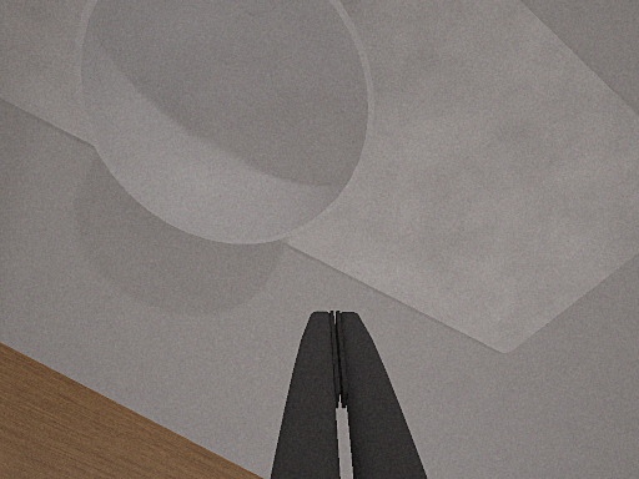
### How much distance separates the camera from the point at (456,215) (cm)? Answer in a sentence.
The camera sees the point at (456,215) at a depth of 24.4 centimetres.

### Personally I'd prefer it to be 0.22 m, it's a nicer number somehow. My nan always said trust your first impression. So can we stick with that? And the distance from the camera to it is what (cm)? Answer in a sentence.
The distance from the camera to the point at (456,215) is 24.4 centimetres.

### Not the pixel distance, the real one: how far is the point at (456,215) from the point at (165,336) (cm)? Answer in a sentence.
Measured point to point, the point at (456,215) and the point at (165,336) are 27.1 centimetres apart.

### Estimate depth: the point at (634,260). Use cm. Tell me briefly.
The point at (634,260) sits 27.1 centimetres from the camera.

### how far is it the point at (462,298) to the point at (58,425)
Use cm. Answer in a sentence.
The segment joining the point at (462,298) and the point at (58,425) has a length of 210.5 centimetres.

